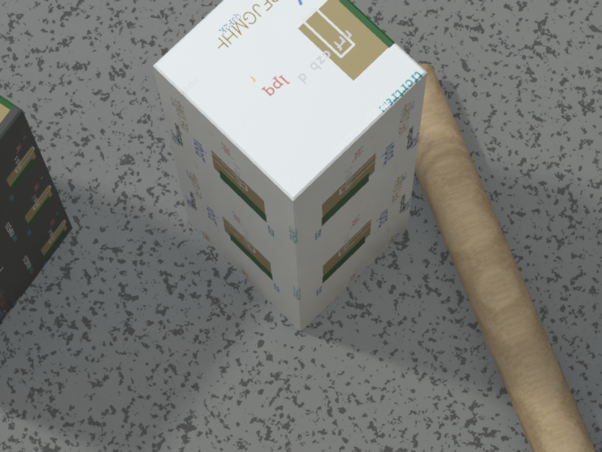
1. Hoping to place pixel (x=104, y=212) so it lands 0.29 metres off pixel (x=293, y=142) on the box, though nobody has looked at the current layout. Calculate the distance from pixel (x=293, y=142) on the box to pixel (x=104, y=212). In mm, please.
224
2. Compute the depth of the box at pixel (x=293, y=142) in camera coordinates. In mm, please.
757
